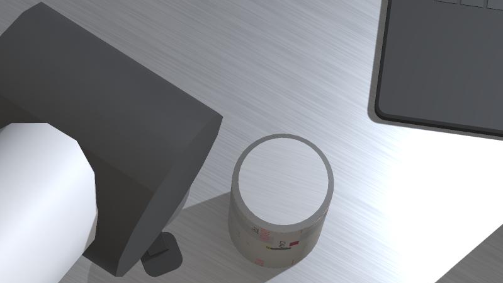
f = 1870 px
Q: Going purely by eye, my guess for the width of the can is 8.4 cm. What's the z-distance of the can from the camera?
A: Roughly 119.9 cm from the viewpoint.
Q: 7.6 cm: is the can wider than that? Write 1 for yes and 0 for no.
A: 0
